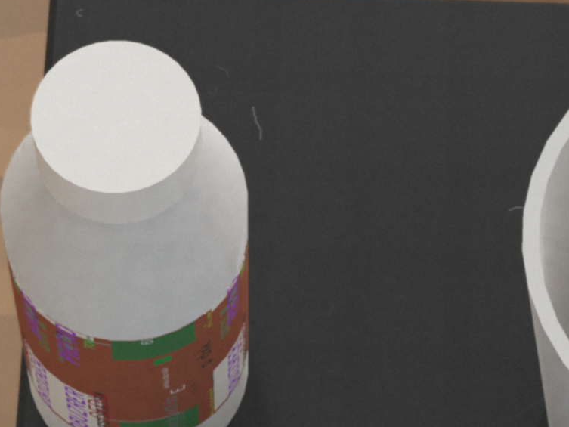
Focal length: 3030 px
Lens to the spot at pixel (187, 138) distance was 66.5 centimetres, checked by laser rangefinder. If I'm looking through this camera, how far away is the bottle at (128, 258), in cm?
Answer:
68.4 cm
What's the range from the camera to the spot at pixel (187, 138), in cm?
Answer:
66.5 cm
